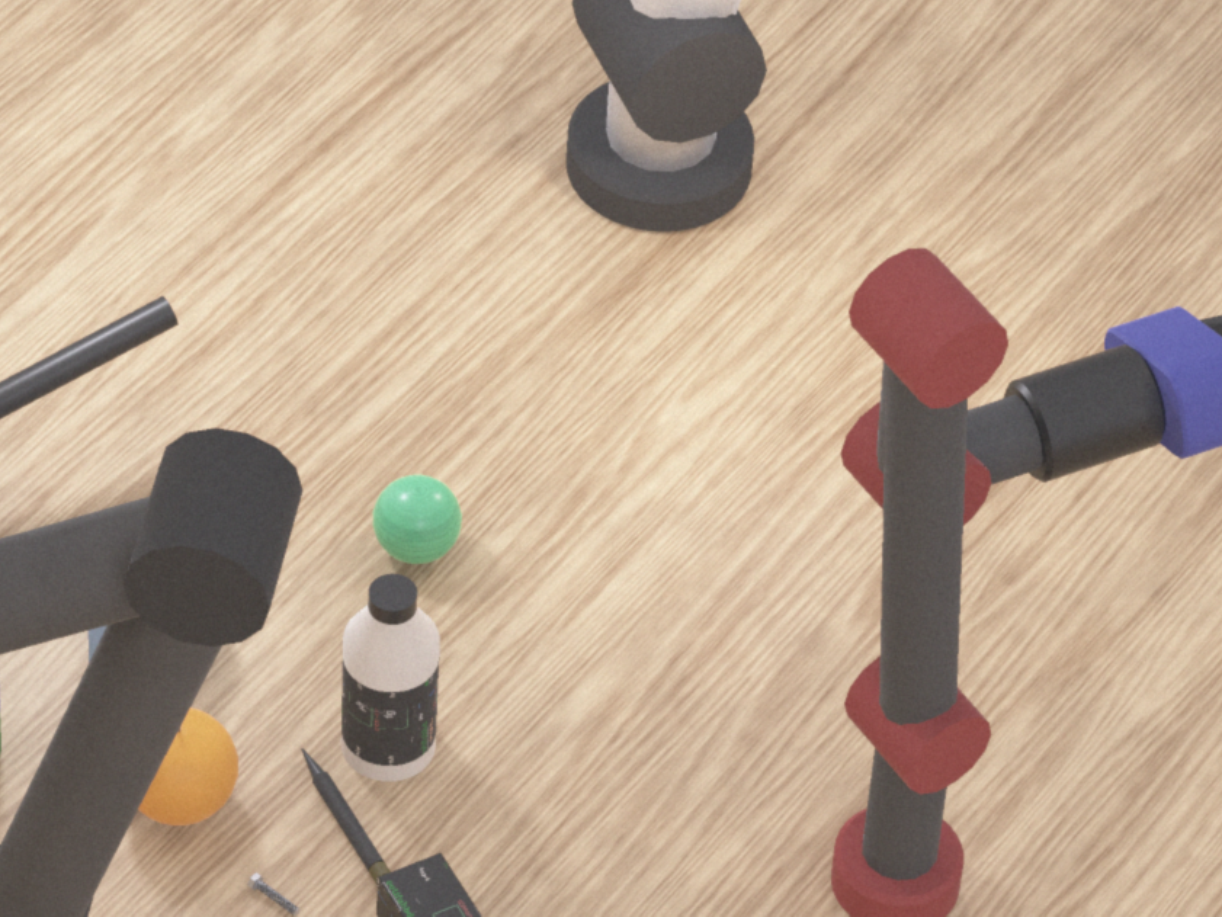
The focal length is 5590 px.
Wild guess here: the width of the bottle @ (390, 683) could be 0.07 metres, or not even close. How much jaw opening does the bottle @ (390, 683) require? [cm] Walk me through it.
Distance ≈ 341.9 cm
Edges: (343, 676), (438, 679)
Size in the image = √((438 - 343)² + (679 - 676)²) = 95 px
Physical size = distance × size in the image / focal length = 341.9 × 95 / 5590 = 5.8 cm
